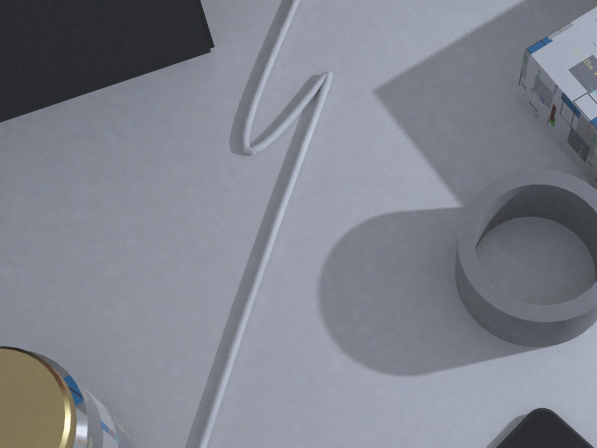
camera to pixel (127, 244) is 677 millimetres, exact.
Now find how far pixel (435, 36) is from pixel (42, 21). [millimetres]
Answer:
Straight line: 253 millimetres.
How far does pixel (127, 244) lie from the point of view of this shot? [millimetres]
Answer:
677 millimetres from the camera.
